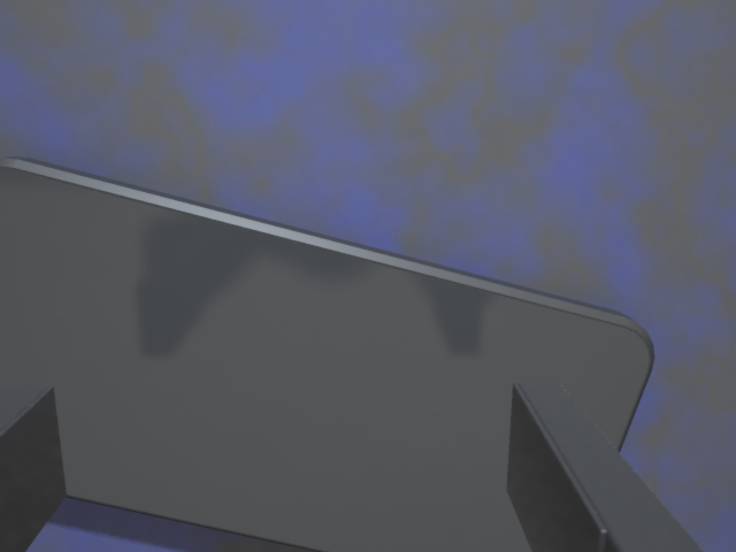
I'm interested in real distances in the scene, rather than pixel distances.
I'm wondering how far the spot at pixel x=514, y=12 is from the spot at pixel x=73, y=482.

In the real scene, the spot at pixel x=73, y=482 and the spot at pixel x=514, y=12 are separated by 13.7 cm, point to point.

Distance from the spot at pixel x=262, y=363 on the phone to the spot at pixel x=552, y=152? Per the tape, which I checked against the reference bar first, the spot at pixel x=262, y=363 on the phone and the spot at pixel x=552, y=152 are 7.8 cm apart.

From the spot at pixel x=262, y=363 on the phone to the spot at pixel x=552, y=152 it is 7.8 cm.

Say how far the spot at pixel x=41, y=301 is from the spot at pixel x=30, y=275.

Going straight from the spot at pixel x=41, y=301 to the spot at pixel x=30, y=275 covers 0.6 cm.

